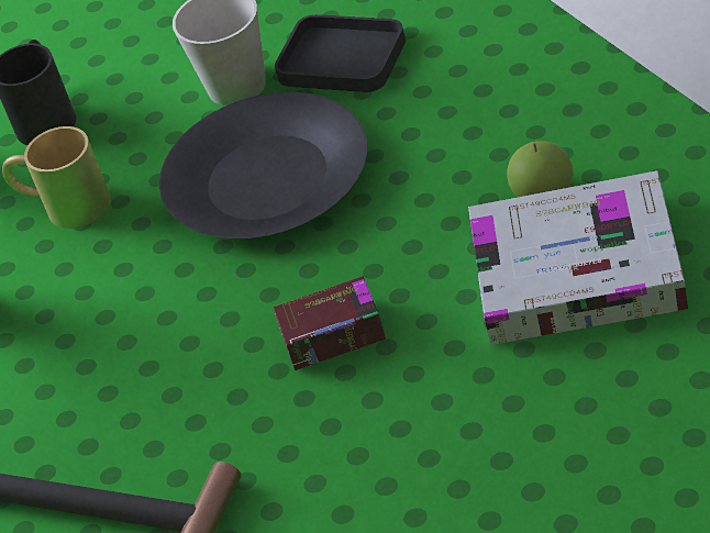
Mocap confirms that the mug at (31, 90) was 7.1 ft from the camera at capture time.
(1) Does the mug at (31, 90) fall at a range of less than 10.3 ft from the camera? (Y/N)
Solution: Y.
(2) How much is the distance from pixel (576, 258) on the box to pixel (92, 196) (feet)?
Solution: 1.7 ft.
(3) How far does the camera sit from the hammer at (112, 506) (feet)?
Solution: 5.9 ft.
